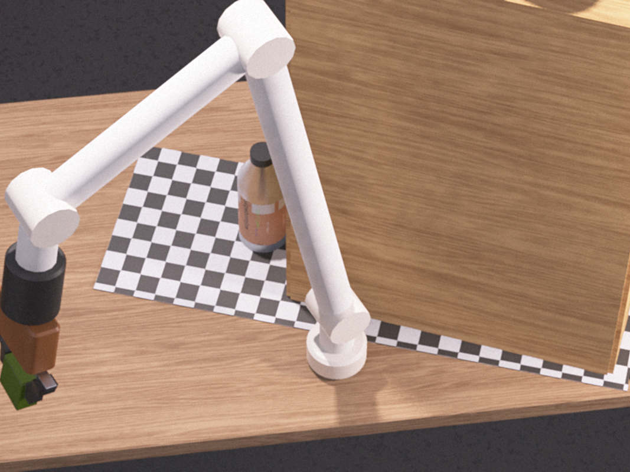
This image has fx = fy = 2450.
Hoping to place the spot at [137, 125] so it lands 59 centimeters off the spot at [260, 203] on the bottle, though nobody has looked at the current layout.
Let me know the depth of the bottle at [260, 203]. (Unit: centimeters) 296
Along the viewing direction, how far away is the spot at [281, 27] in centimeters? 239
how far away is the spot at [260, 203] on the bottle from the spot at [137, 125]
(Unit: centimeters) 57
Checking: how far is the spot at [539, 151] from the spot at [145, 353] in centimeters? 59
